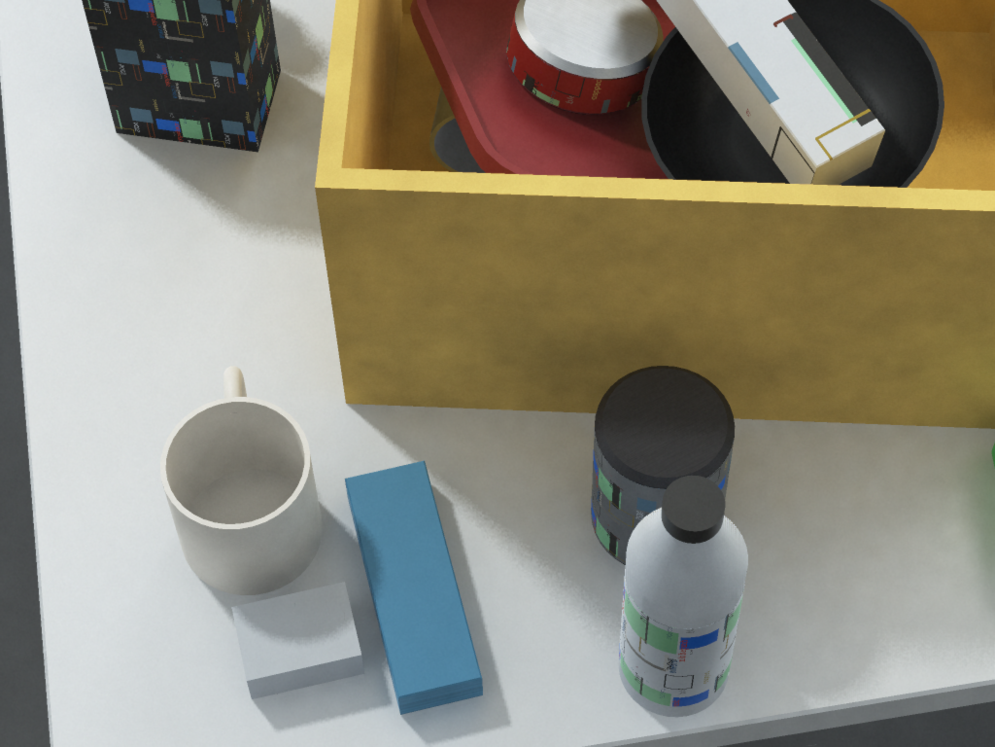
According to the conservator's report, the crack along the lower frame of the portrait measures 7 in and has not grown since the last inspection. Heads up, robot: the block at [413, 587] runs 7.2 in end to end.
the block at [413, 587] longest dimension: 7.2 in
